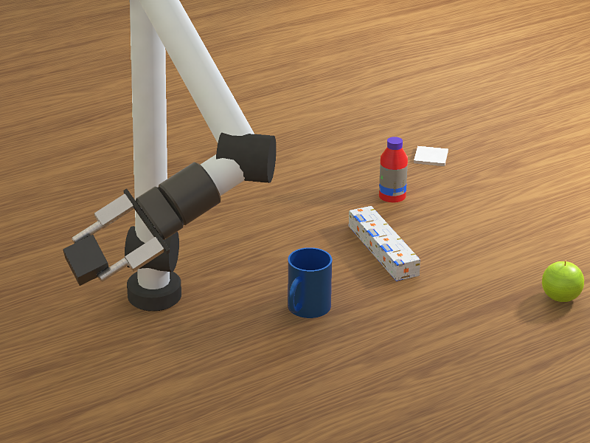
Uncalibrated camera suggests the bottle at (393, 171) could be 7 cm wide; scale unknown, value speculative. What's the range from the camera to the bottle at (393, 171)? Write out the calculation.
Actual size ≈ 5.2 cm
Edge pixels: (379, 168), (406, 170)
Size in the image = √((406 - 379)² + (170 - 168)²) = 27 px
Focal length ≈ 1430 px
Distance from the camera = focal length · actual size / size in the image = 1430 · 5.2 / 27 = 275.4 cm
